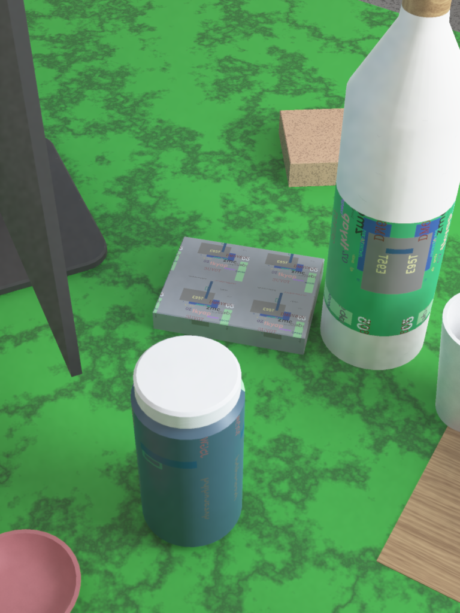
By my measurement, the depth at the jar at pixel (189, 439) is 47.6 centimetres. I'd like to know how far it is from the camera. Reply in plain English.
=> The jar at pixel (189, 439) sits 47.6 centimetres from the camera.
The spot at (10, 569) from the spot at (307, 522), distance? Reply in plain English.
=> In the real scene, the spot at (10, 569) and the spot at (307, 522) are separated by 17.7 centimetres, point to point.
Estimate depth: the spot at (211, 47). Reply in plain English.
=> The z-distance from the camera to the spot at (211, 47) is 97.2 centimetres.
